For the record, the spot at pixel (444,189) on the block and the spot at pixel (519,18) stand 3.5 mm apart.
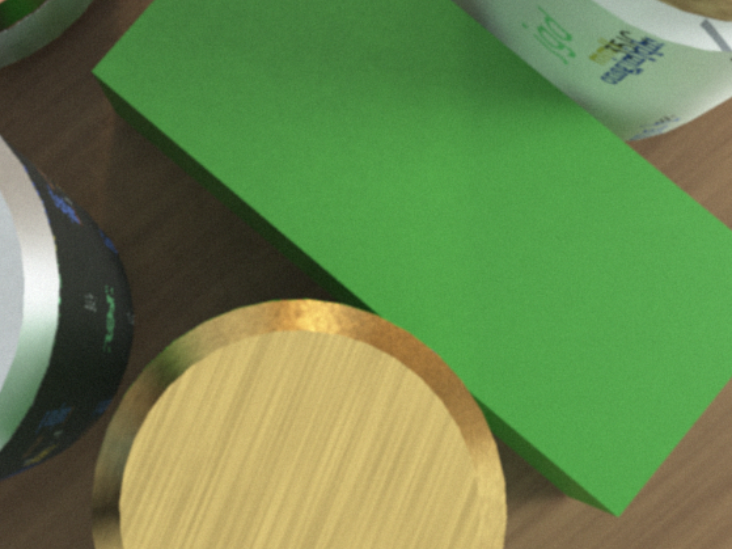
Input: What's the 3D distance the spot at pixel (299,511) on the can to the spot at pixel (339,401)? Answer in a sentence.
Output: I get 1.5 cm.
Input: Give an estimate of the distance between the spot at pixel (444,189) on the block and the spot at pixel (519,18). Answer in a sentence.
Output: 3.5 mm can't be right. It looks like about 3.5 cm.
